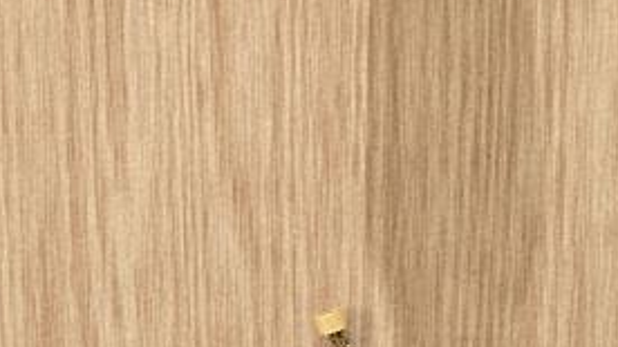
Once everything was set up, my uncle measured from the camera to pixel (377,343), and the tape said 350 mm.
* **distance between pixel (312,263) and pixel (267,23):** 65 mm
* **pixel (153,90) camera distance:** 356 mm
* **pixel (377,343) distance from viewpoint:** 350 mm
